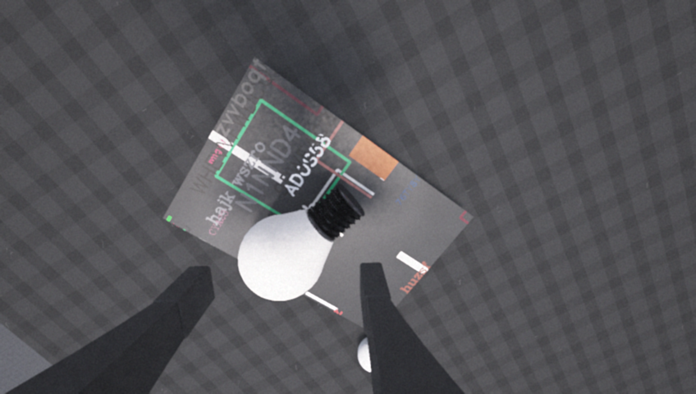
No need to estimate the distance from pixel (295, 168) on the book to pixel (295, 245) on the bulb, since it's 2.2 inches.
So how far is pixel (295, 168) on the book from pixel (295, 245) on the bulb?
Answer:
2.2 inches
